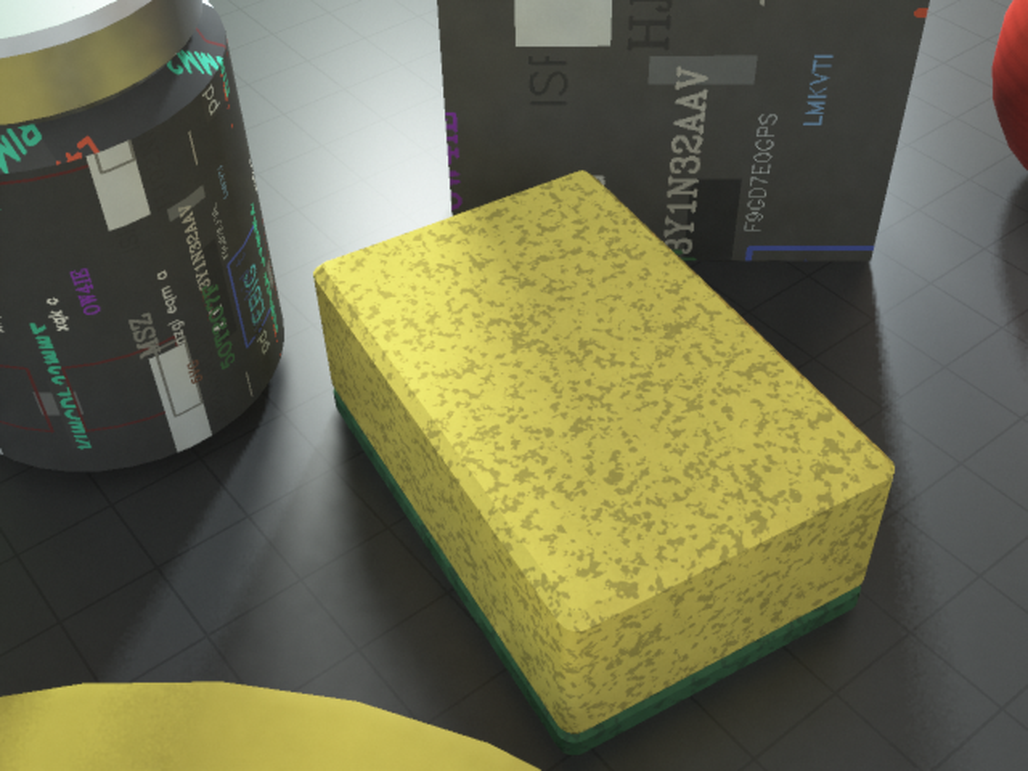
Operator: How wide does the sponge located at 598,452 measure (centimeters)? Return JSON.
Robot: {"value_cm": 7.1}
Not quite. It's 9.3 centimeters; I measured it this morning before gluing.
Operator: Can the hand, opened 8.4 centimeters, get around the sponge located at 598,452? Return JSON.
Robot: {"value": false}
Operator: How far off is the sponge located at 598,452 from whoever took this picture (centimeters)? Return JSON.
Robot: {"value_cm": 26.8}
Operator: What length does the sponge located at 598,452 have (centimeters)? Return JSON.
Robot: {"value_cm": 13.1}
